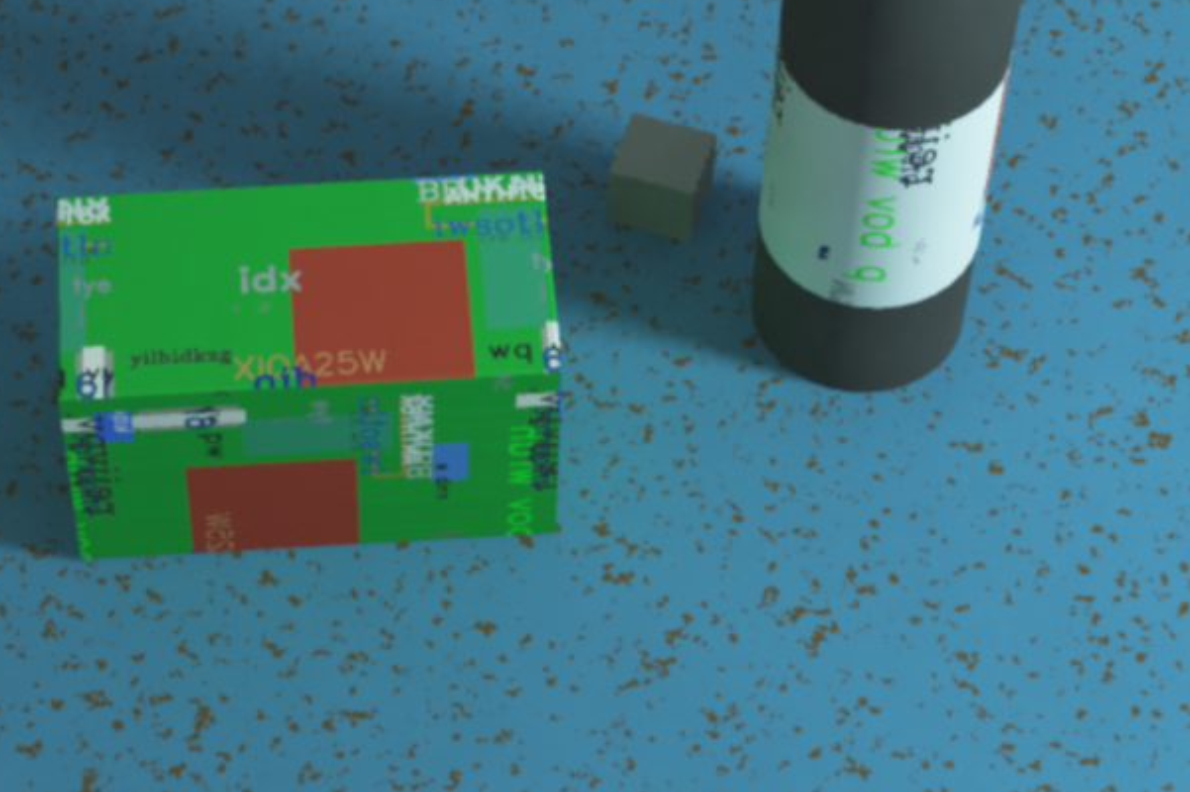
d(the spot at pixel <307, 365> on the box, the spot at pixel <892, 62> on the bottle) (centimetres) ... 16.6
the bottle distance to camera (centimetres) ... 98.3
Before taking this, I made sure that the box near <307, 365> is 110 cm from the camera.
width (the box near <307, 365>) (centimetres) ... 13.9
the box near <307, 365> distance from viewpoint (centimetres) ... 110
